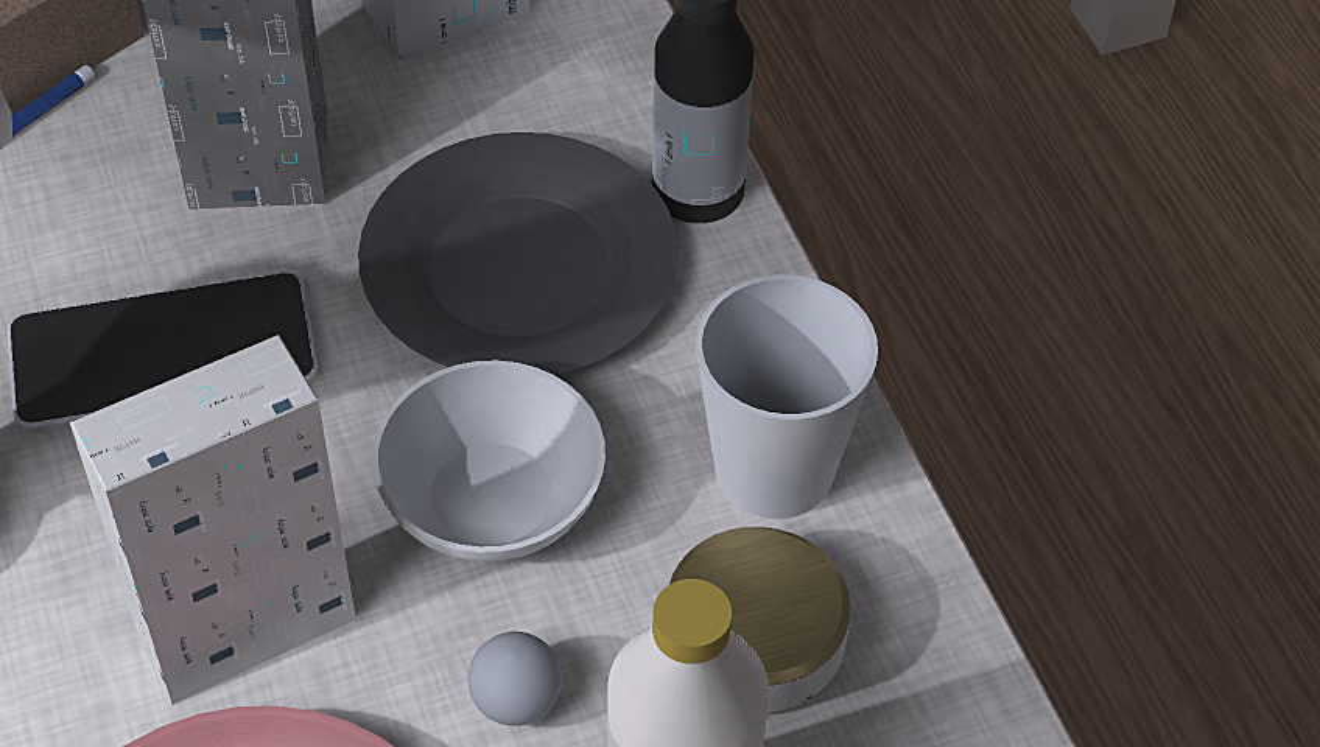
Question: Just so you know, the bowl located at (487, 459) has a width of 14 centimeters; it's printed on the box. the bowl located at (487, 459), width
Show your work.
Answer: True size ≈ 14.0 cm (your figure)
No estimate is needed, so the answer is 14.0 cm.
